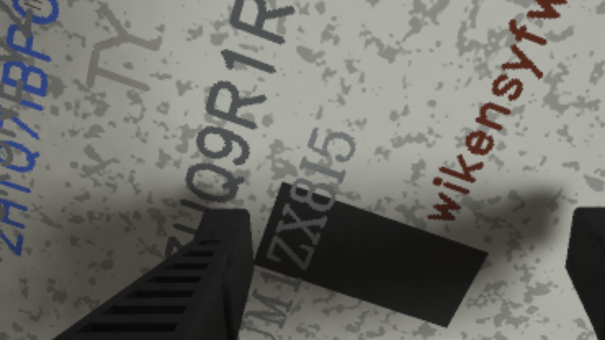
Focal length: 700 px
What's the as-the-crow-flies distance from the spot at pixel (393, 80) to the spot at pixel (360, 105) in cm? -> It comes to 0.9 centimeters.
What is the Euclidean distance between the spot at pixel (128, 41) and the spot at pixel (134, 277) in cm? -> Straight line: 6.1 centimeters.
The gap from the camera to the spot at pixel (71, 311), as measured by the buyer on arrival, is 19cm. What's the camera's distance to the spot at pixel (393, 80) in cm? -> Depth: 14.9 centimeters.
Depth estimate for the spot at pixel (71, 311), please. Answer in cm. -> Depth: 19 centimeters.
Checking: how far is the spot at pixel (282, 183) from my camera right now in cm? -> The depth is 16.4 centimeters.
